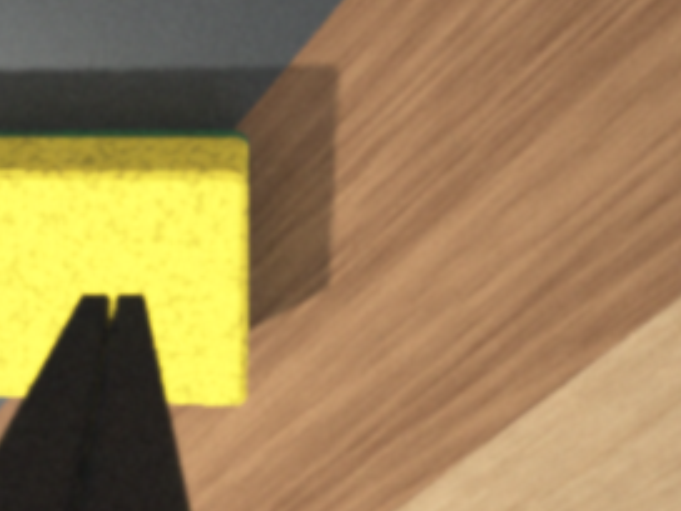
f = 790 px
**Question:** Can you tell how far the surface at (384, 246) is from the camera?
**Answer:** The scene depth at the surface at (384, 246) is 25.6 centimeters.

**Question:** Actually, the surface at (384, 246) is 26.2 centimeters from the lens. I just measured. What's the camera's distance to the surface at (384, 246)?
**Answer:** The depth of the surface at (384, 246) is 26.2 centimeters.

